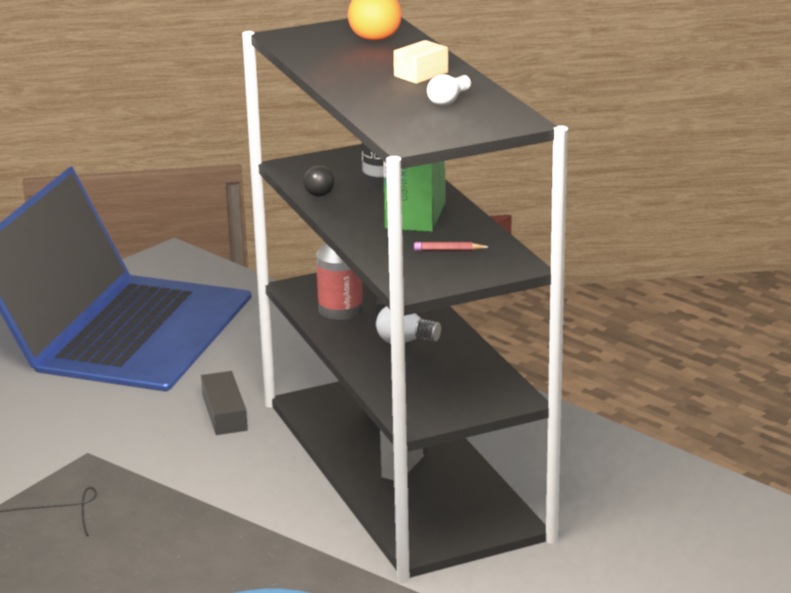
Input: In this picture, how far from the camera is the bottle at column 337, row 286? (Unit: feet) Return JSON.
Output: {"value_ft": 8.2}
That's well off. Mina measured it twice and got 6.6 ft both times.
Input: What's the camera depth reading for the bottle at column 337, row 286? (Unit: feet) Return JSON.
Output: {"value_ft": 6.6}
